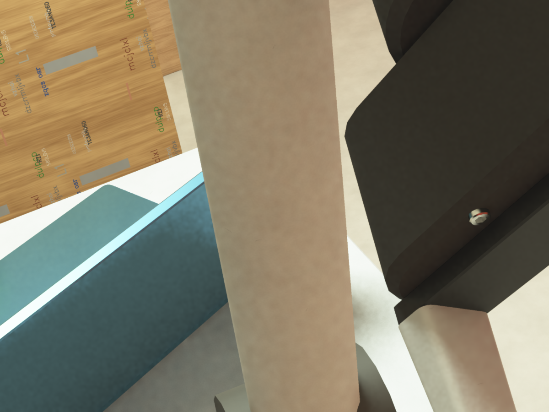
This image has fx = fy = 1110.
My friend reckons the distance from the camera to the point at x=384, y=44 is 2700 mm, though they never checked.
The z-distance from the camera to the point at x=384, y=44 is 2739 mm.
